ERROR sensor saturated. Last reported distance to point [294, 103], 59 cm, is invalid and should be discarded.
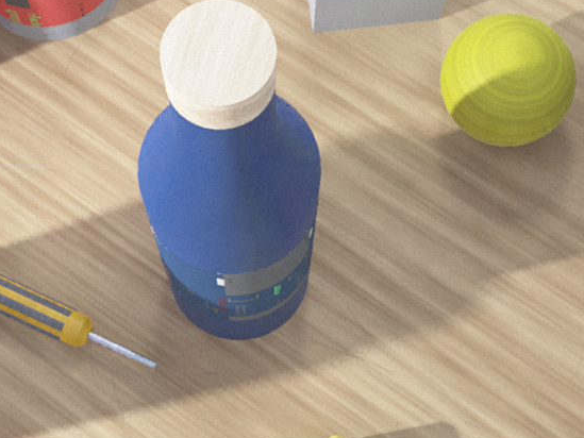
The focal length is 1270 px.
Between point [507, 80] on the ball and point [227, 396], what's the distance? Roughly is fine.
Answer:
17 cm
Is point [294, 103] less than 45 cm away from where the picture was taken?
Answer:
no
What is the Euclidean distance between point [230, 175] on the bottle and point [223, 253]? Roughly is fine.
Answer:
4 cm
